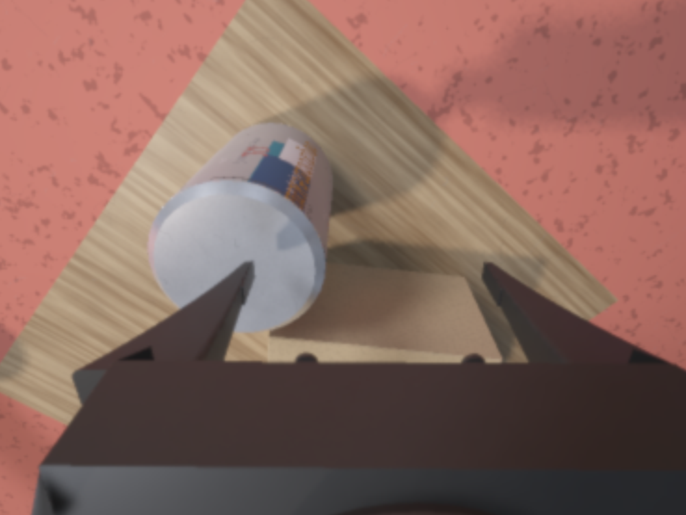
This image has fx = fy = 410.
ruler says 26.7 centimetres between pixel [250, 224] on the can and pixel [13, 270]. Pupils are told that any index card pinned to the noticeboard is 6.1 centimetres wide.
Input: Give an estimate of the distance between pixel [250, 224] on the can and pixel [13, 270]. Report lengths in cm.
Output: 26.7 centimetres
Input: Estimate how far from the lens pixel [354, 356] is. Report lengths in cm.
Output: 24.3 centimetres
